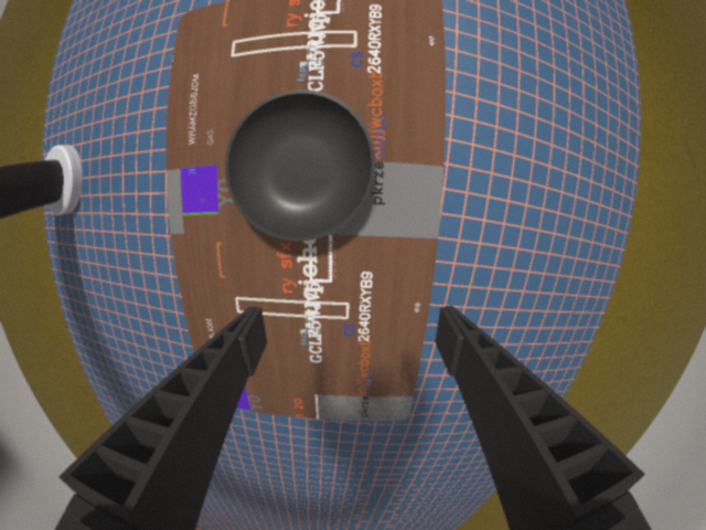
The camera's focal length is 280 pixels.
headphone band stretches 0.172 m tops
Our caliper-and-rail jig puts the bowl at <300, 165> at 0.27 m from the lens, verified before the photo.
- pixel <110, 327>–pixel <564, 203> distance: 0.701 m.
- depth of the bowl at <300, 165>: 0.27 m.
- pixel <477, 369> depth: 0.094 m.
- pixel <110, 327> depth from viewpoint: 0.348 m.
